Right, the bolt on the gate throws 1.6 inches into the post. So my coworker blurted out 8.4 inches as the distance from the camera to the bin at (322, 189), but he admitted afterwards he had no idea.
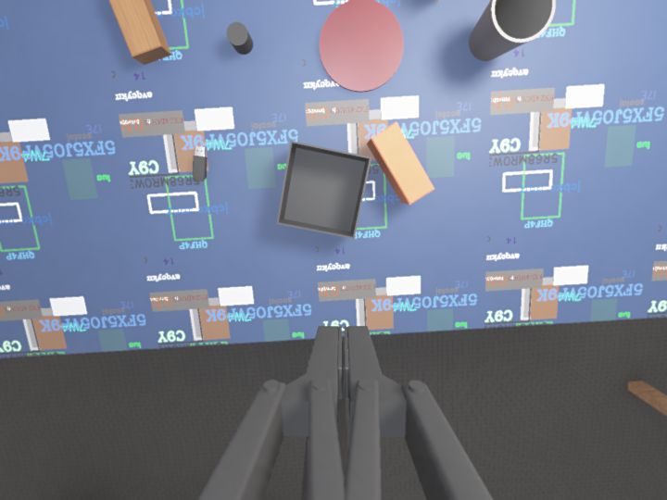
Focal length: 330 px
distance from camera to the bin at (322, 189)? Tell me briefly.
About 17.1 inches.

